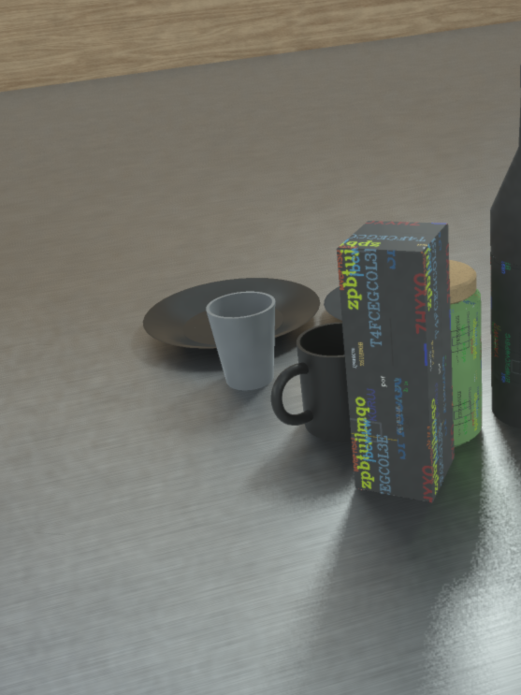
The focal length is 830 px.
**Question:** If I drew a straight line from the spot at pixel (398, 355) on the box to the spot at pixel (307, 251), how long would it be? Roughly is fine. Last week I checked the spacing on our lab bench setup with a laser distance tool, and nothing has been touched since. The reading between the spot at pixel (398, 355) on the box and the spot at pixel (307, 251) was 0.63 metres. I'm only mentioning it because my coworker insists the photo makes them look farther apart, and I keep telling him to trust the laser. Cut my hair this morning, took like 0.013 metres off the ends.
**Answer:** The 3D distance between the spot at pixel (398, 355) on the box and the spot at pixel (307, 251) comes to 0.63 metres.

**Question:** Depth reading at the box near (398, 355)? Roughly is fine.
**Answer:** Seen from the camera, the box near (398, 355) lies at a depth of 0.59 metres.

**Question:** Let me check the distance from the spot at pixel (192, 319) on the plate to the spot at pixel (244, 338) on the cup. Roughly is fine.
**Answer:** The distance from the spot at pixel (192, 319) on the plate to the spot at pixel (244, 338) on the cup is 0.22 metres.

